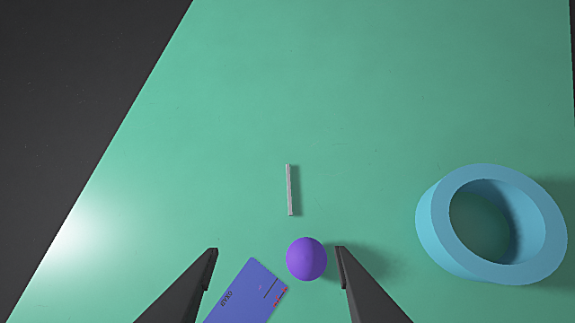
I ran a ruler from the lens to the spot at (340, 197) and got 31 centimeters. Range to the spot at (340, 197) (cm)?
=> Based on your figure, 31 centimeters.
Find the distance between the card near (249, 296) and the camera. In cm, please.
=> 28.4 centimeters.
